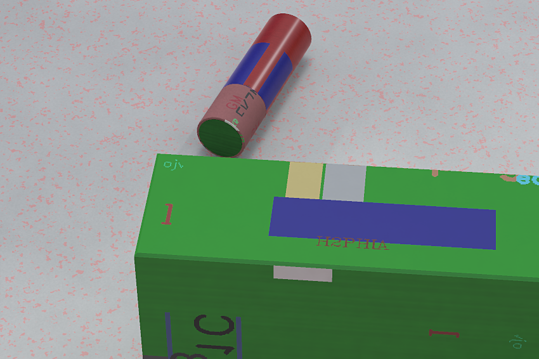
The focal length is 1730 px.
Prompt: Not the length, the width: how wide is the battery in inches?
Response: 0.7 inches

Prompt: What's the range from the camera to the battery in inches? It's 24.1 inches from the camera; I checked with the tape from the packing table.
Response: 24.1 inches

